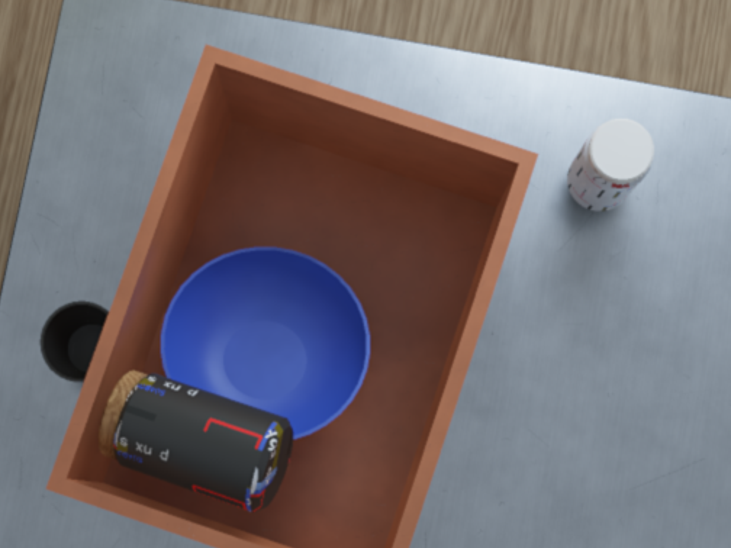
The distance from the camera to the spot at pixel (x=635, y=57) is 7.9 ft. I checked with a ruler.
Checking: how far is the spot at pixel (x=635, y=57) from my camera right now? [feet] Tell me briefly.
In camera coordinates, the spot at pixel (x=635, y=57) has a depth of 7.9 ft.

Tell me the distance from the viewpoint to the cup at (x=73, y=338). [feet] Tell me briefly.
The depth of the cup at (x=73, y=338) is 5.4 ft.

